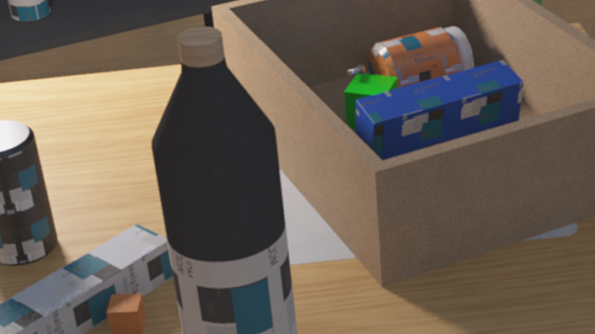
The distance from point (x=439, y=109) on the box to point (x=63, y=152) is 422 mm.
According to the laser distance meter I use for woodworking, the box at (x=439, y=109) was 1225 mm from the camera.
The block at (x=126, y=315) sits 1098 mm from the camera.
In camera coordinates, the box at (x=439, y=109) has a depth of 1225 mm.
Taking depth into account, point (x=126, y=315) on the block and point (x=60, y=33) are 1449 mm apart.
